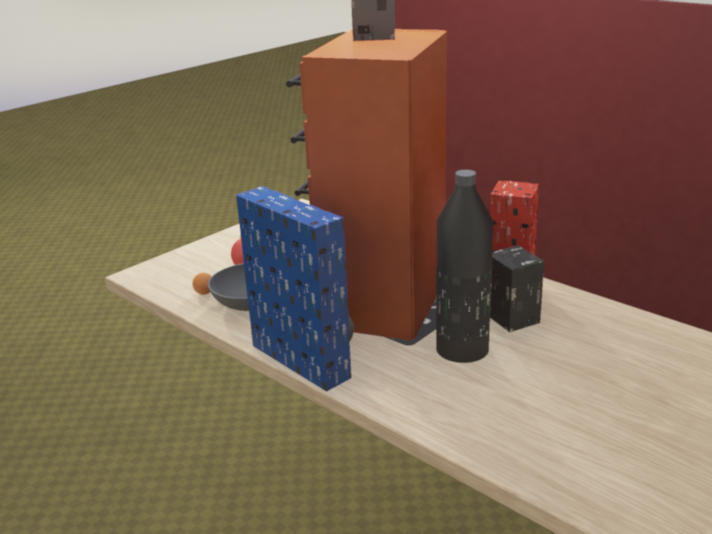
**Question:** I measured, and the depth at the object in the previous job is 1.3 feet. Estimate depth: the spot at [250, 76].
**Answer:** Along the camera's viewing axis, the spot at [250, 76] is 20.3 feet out.

